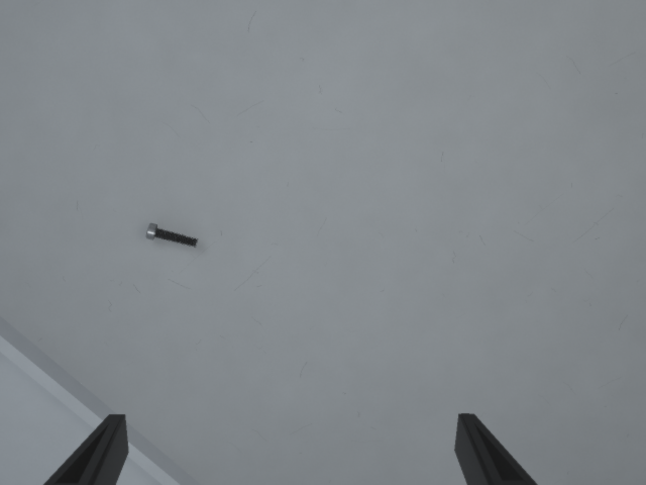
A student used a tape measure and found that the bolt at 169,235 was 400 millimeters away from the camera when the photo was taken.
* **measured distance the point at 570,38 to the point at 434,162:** 114 millimeters
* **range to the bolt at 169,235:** 400 millimeters
